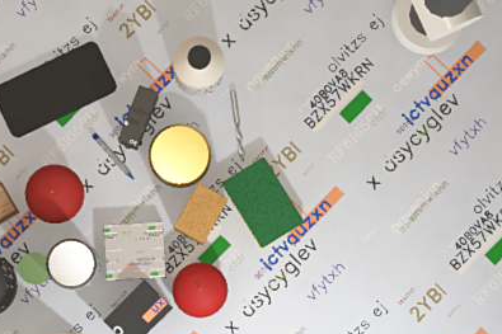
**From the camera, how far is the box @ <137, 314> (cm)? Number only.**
240

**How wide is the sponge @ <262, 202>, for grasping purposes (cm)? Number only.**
7

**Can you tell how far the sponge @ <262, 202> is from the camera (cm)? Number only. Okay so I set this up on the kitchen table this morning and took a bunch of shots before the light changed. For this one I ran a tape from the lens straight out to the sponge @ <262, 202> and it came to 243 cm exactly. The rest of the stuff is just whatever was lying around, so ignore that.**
243

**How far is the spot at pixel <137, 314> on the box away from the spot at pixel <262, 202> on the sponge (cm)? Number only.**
23

